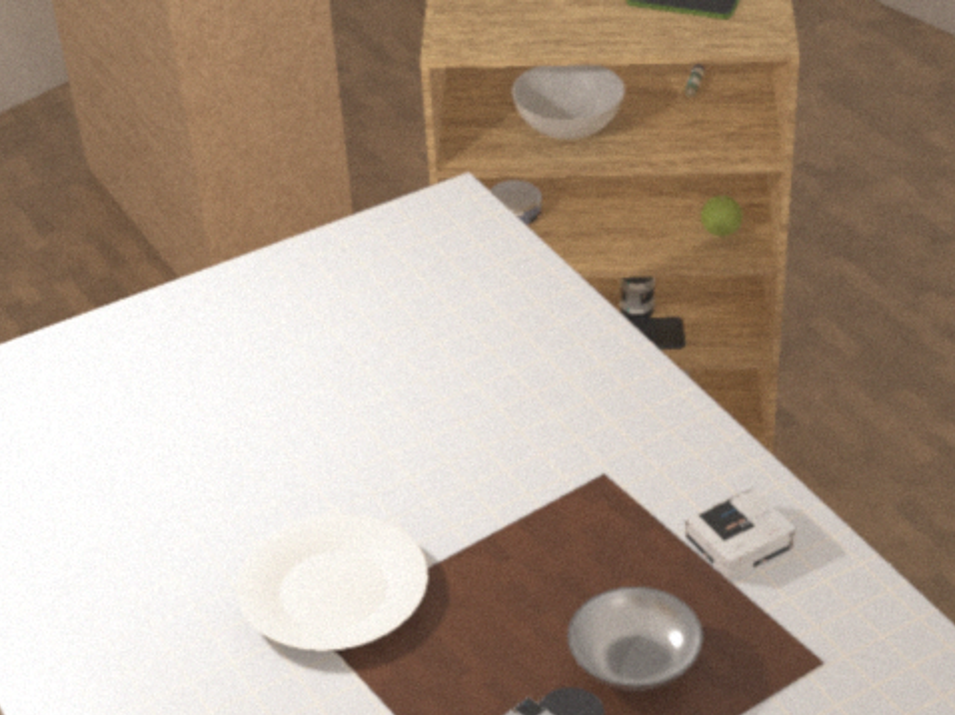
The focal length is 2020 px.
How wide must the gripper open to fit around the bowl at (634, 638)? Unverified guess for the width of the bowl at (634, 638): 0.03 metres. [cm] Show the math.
Depth ≈ 197.8 cm
Endpoints: (568, 639), (700, 639)
Size in pixels = 700 − 568 = 132 px
True size = depth × size in pixels ÷ focal length = 197.8 × 132 ÷ 2020 = 12.9 cm
